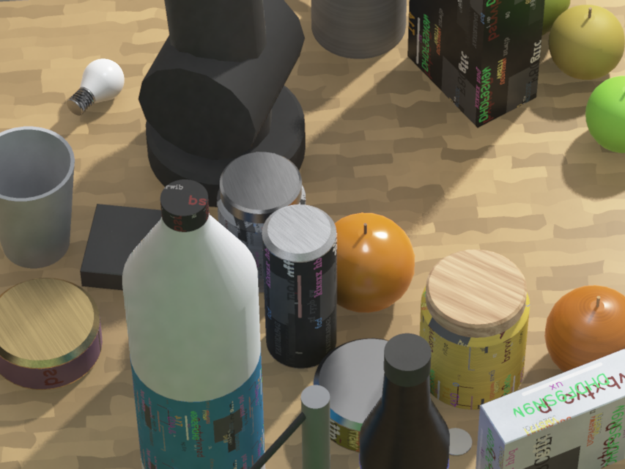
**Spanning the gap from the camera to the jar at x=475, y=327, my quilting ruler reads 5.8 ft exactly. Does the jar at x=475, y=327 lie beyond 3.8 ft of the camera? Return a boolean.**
True

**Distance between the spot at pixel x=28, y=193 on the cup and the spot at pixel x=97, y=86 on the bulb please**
About 0.4 ft

